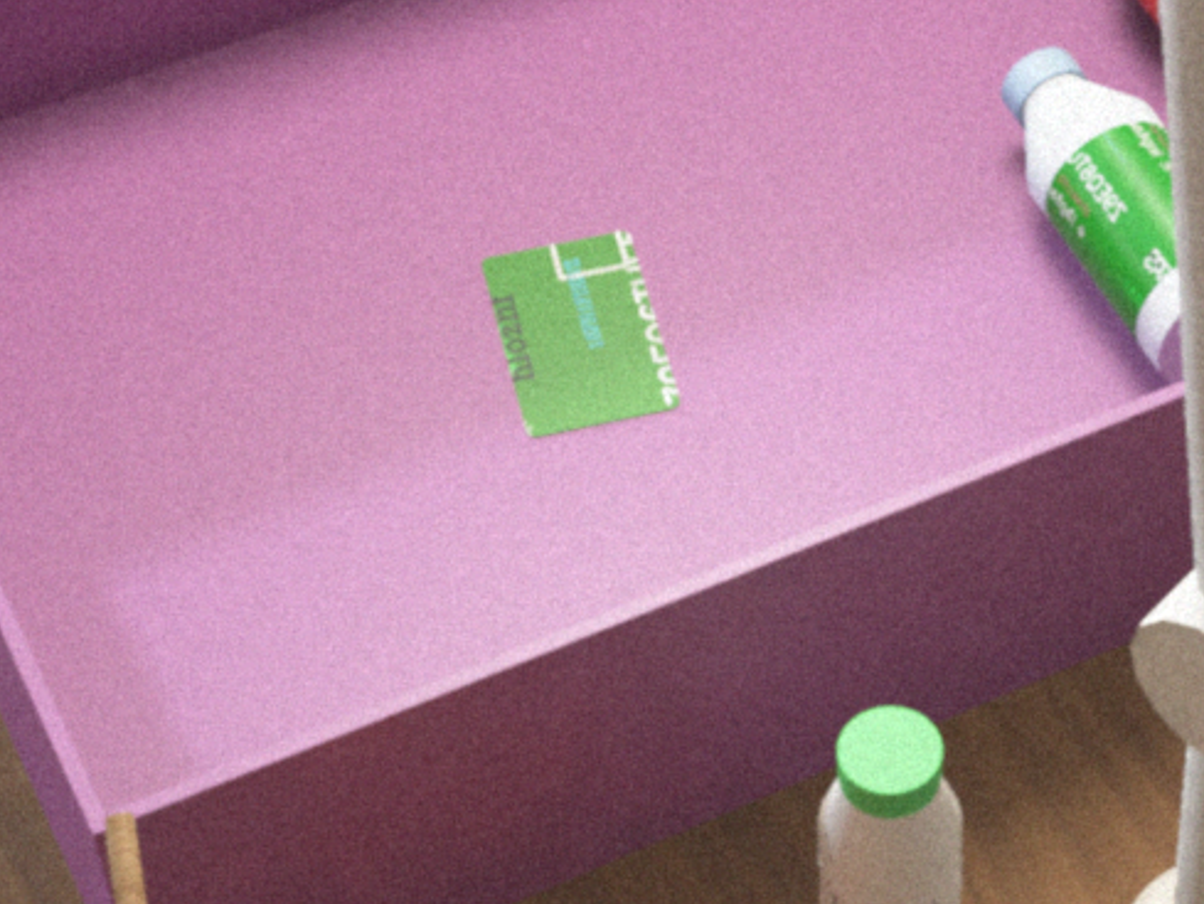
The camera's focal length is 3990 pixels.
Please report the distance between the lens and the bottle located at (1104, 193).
1.39m.
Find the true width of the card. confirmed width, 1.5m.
1.5m can't be right. It looks like about 0.05m.
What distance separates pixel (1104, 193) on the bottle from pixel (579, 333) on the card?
0.19m.
